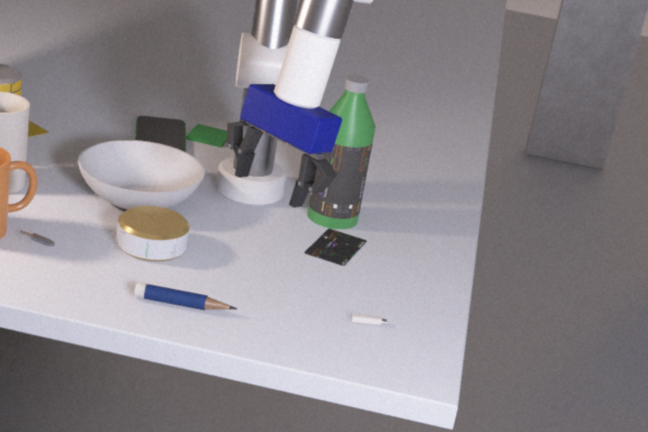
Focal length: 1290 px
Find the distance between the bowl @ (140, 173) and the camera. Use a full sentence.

The camera sees the bowl @ (140, 173) at a depth of 1.69 m.

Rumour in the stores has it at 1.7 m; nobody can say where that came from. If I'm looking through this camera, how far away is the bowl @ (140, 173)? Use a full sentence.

Along the camera's viewing axis, the bowl @ (140, 173) is 1.69 m out.

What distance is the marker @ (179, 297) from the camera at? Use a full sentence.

Measured from the camera, the marker @ (179, 297) is 1.41 m away.

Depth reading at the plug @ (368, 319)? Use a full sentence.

Seen from the camera, the plug @ (368, 319) lies at a depth of 1.45 m.

